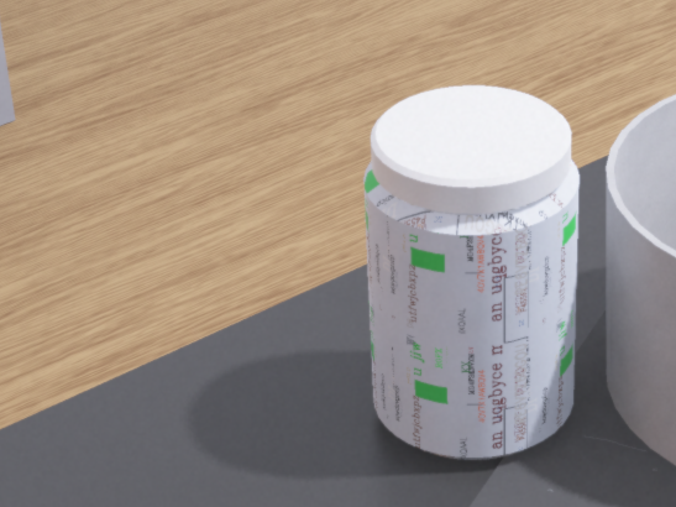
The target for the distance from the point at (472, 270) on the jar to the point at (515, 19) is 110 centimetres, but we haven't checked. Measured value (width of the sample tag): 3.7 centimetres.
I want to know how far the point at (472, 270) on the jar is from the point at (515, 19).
218.2 centimetres
